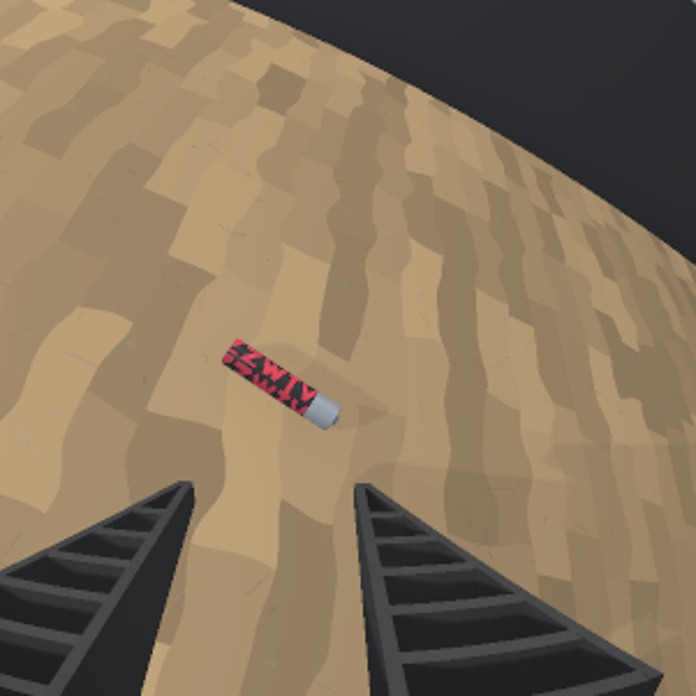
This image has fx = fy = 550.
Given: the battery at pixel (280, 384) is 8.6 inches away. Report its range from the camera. 8.6 inches.
